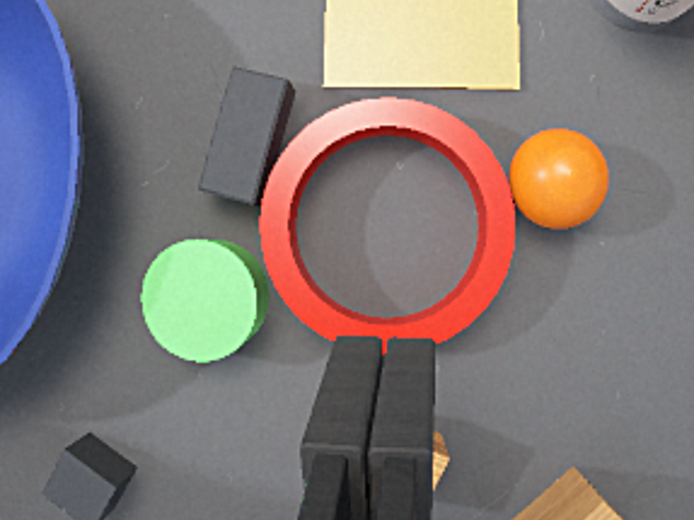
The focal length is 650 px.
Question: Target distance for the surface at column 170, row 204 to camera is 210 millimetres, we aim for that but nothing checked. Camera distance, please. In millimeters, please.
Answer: The camera is separated from the surface at column 170, row 204 by 271 millimetres.

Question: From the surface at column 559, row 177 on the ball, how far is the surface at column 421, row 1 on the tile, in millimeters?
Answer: From the surface at column 559, row 177 on the ball to the surface at column 421, row 1 on the tile it is 100 millimetres.

